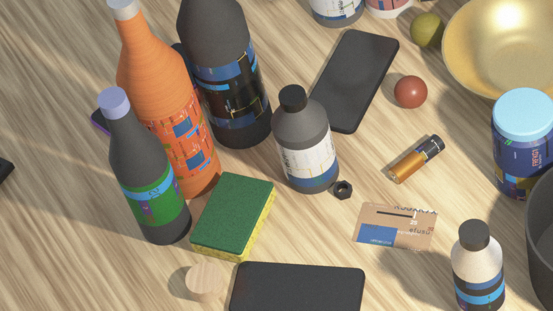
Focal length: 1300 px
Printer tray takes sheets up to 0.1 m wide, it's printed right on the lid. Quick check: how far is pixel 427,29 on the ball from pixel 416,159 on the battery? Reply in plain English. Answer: I'd say 0.18 m.
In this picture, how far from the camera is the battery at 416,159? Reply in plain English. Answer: It's about 1.47 m away.
